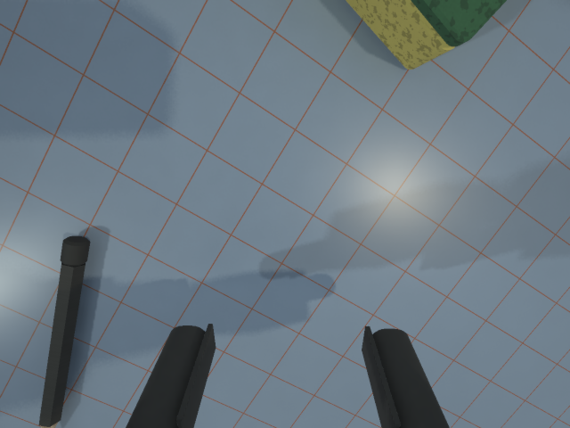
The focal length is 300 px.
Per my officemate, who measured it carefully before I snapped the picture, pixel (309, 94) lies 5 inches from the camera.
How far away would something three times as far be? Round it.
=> 15 inches
